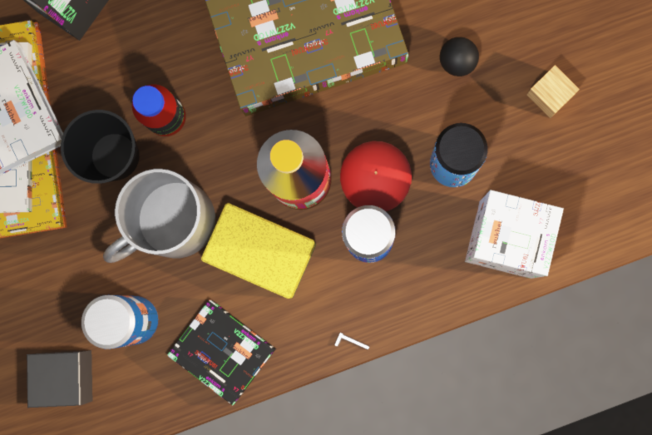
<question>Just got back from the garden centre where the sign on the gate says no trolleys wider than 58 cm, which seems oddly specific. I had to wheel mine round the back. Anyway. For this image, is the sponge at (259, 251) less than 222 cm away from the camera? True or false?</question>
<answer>true</answer>
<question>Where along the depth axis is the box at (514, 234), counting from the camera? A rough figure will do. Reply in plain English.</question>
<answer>I'd estimate 118 cm.</answer>
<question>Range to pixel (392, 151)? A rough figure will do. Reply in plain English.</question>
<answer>Approximately 126 cm.</answer>
